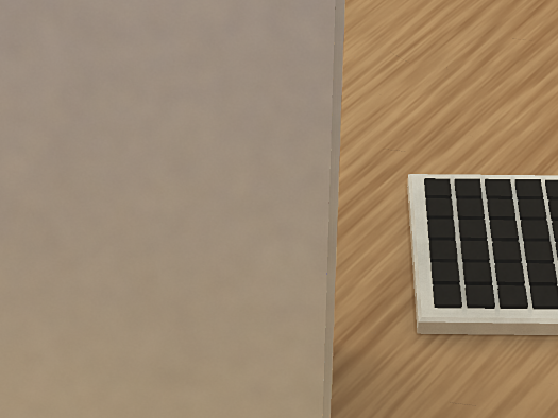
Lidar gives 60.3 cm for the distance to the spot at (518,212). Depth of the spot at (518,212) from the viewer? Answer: The camera is separated from the spot at (518,212) by 60.3 cm.
